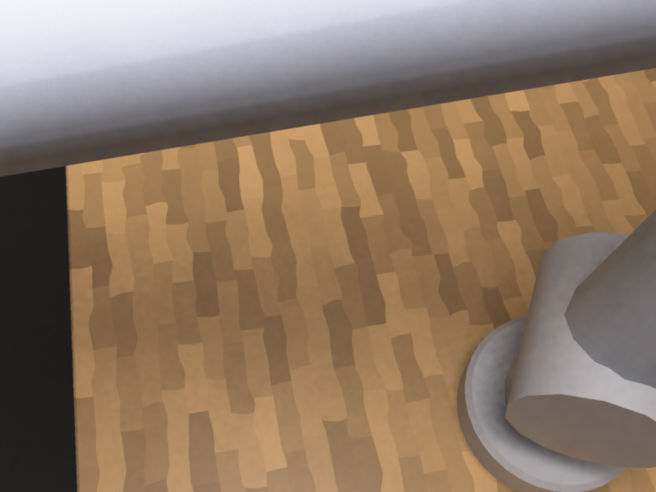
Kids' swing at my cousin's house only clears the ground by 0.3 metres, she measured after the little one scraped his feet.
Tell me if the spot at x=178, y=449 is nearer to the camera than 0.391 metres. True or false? false
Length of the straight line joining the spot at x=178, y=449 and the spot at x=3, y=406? around 0.936 metres
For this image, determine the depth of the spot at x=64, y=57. around 0.168 metres
